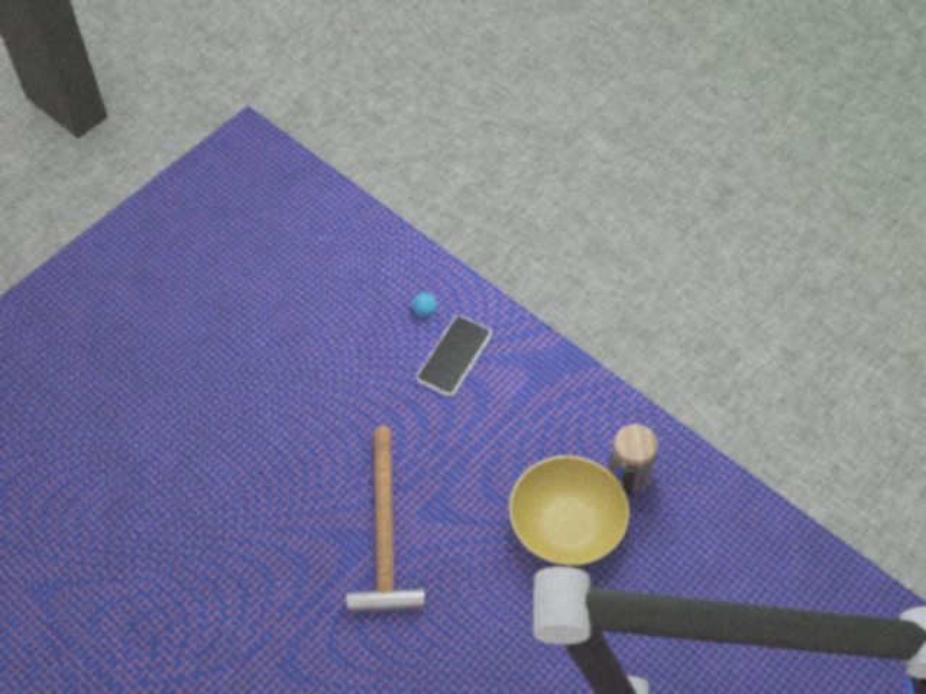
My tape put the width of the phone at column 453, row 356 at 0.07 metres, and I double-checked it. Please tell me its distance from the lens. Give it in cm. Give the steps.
Physical size = 7.0 cm (as stated)
Endpoints: (437, 345), (471, 367)
Size in pixels = √((471 − 437)² + (367 − 345)²) = 40 px
Focal length ≈ 1350 px
Distance = focal length × physical size ÷ size in pixels = 1350 × 7.0 ÷ 40 = 236.2 cm
